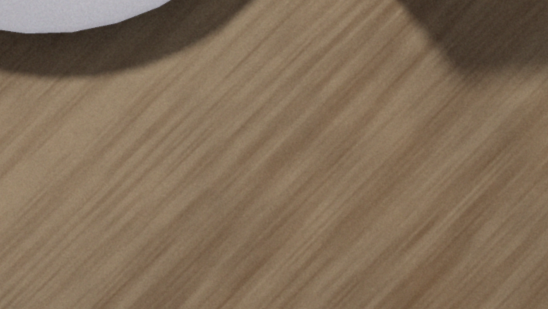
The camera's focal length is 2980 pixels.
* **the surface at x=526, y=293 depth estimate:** 1.48 metres
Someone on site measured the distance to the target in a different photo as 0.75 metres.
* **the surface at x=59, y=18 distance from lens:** 1.5 metres
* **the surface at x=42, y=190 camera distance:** 1.49 metres
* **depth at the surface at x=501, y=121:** 1.5 metres
